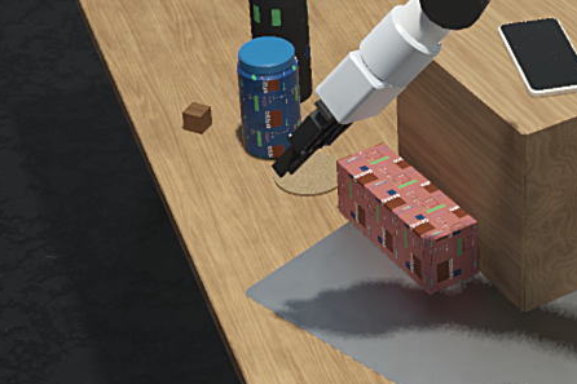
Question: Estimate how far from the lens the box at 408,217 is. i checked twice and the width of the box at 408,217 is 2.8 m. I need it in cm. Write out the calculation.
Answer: 2.8 m can't be right, so I'll go by the picture.
Actual span ≈ 9.8 cm
Endpoints: (379, 246), (434, 186)
Apparent span = √((434 - 379)² + (246 - 186)²) = 81 px
Focal length ≈ 1970 px
Depth = focal length · actual span / apparent span = 1970 · 9.8 / 81 = 238.3 cm
